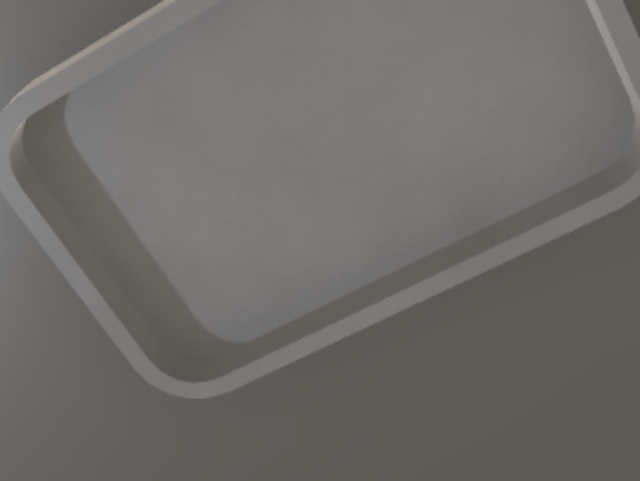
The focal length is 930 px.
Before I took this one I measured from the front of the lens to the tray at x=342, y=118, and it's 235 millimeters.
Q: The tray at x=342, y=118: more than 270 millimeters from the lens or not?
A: Nope.
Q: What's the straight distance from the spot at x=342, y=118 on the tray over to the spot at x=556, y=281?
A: The direct distance between the spot at x=342, y=118 on the tray and the spot at x=556, y=281 works out to 76 millimeters.
